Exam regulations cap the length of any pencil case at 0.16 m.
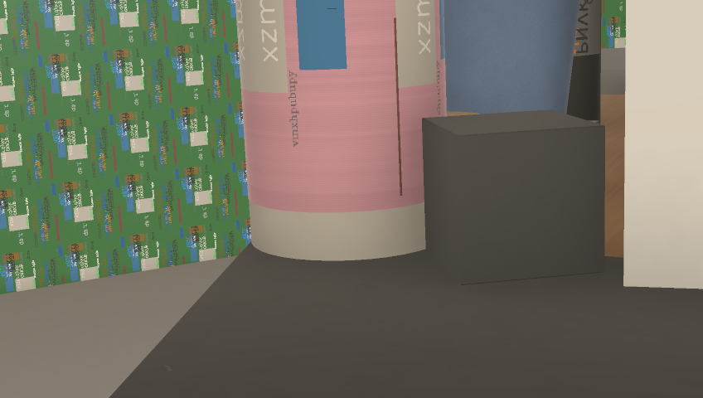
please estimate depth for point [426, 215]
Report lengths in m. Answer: 0.316 m
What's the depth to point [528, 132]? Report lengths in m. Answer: 0.275 m
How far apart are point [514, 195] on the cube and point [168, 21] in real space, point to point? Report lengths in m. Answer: 3.674 m
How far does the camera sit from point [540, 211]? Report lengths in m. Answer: 0.28 m
